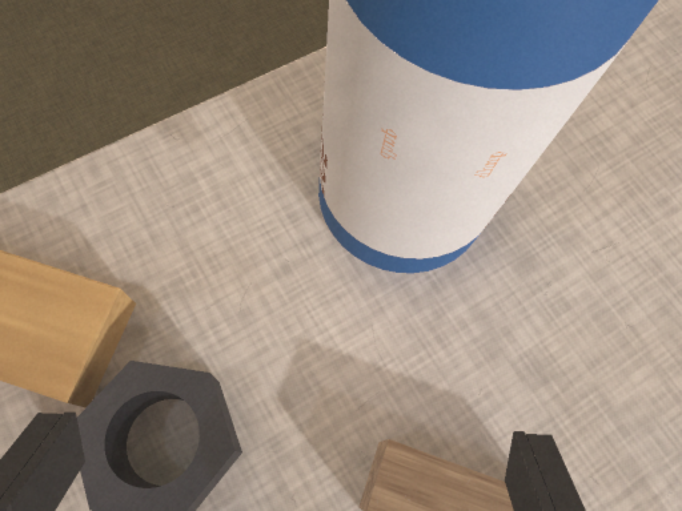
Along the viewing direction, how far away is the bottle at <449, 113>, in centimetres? 10.8cm.
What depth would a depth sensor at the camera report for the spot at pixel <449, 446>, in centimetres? 17.6cm.
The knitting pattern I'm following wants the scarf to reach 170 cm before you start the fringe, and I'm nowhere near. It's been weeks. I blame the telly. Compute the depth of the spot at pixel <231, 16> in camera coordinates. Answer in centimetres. 113.9cm.
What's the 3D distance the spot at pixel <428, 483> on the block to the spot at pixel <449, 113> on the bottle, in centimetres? 9.8cm.
